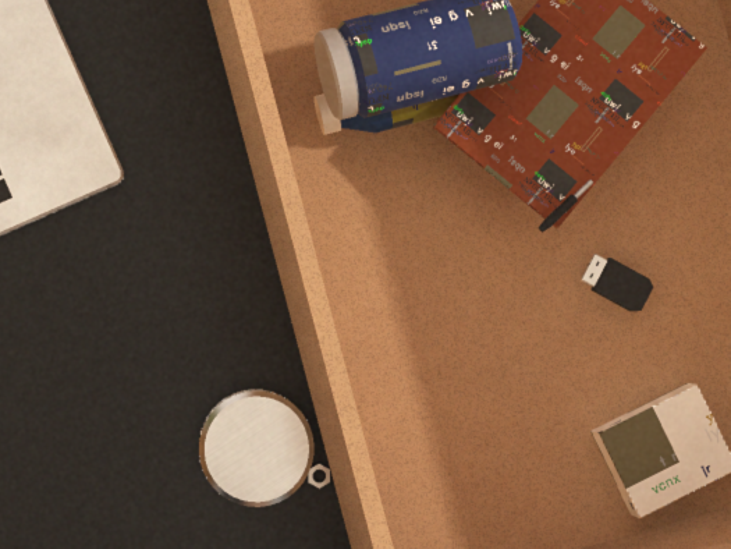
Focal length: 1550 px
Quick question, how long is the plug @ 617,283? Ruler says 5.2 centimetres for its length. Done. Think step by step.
True span ≈ 5.2 cm, as given
Answer: 5.2 cm
